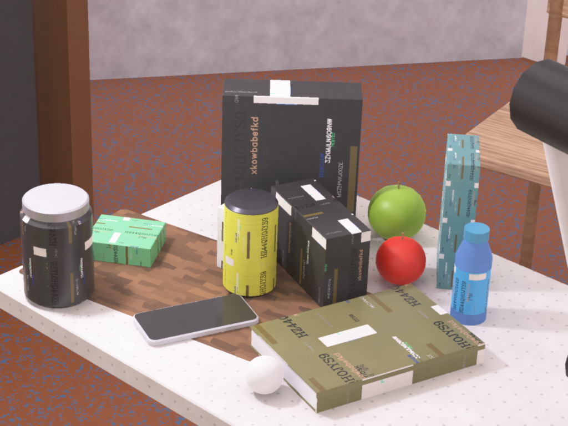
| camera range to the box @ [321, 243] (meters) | 1.81 |
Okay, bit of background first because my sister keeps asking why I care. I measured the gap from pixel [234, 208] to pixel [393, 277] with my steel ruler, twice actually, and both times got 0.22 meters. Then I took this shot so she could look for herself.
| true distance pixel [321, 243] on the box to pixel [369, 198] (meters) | 1.85 |
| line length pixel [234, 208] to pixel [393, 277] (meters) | 0.22 |
